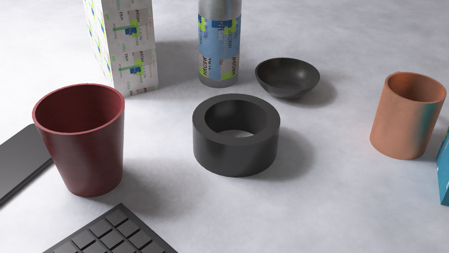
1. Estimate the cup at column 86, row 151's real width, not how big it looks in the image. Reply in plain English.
In reality, the cup at column 86, row 151 is 82 millimetres wide.
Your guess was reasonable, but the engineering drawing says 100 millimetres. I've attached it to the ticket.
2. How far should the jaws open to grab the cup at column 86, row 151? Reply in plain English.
In reality, the cup at column 86, row 151 is 100 millimetres wide.
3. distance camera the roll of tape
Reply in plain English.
The distance from the camera to the roll of tape is 602 millimetres.
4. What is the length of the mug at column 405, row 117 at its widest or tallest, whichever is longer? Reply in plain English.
The span of the mug at column 405, row 117 along its longest direction is 132 millimetres.
